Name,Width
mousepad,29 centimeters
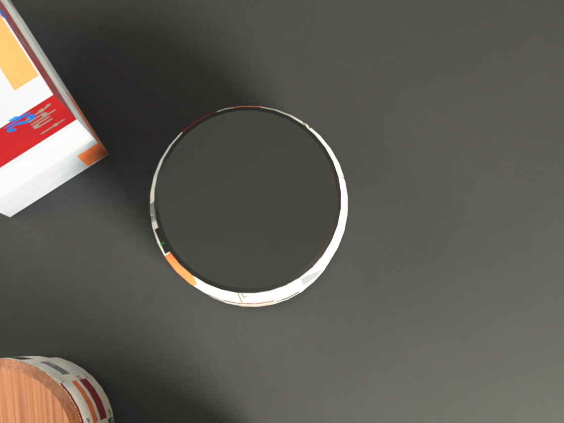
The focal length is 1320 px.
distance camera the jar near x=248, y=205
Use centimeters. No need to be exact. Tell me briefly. About 57 centimeters.
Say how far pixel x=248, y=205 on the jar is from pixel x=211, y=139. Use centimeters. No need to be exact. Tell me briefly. Looks like 3 centimeters.
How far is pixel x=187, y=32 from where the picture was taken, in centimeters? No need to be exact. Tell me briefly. I'd say 68 centimeters.
